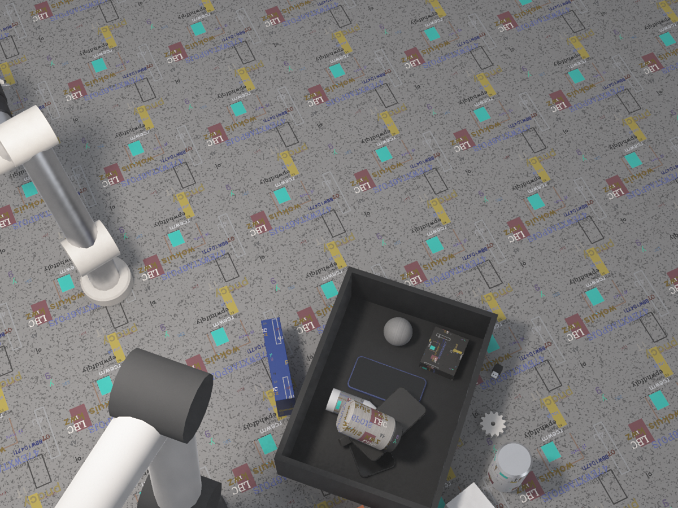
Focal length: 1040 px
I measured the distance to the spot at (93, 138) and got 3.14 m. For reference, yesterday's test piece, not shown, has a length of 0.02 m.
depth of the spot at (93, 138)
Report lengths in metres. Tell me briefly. Depth: 3.14 m.
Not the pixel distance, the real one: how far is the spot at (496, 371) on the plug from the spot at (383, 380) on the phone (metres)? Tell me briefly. 0.31 m
